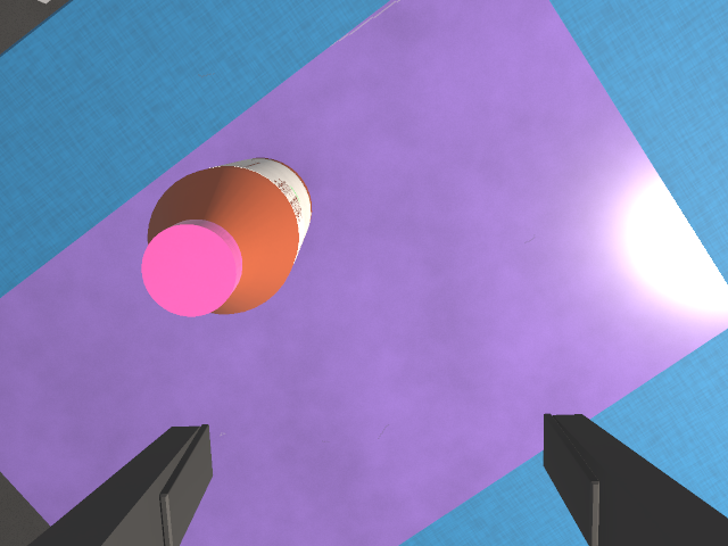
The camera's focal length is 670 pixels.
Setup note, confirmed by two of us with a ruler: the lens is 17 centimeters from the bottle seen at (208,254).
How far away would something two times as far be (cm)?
34 centimetres
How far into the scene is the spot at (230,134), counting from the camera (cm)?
31.3 centimetres
